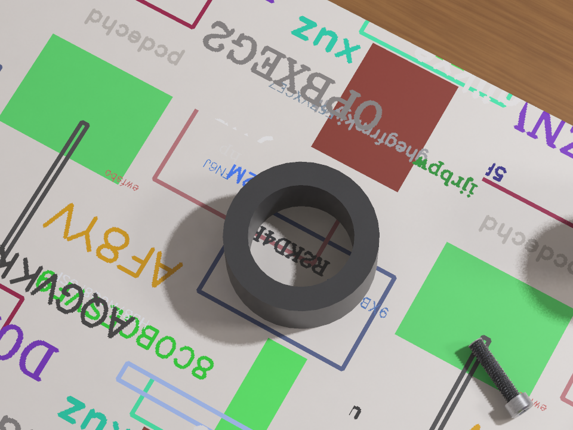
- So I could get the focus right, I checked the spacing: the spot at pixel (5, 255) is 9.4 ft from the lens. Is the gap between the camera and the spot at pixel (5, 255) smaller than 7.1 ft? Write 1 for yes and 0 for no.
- 0
